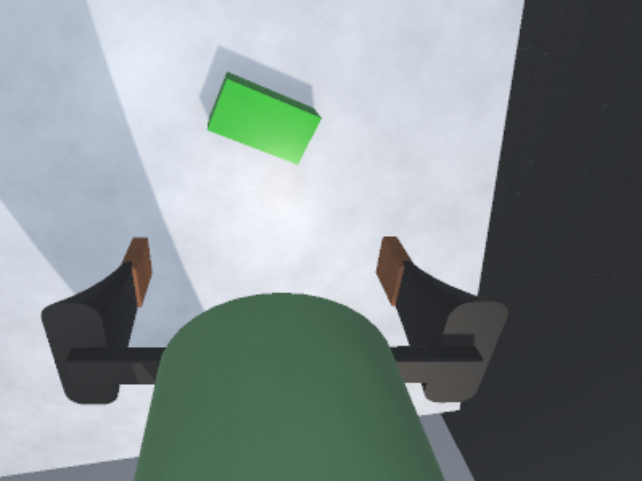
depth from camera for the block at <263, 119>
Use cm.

28 cm.

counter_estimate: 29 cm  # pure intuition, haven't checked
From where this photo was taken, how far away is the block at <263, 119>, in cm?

28 cm.

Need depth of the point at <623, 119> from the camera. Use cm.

121 cm.

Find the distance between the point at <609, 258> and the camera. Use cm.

151 cm.

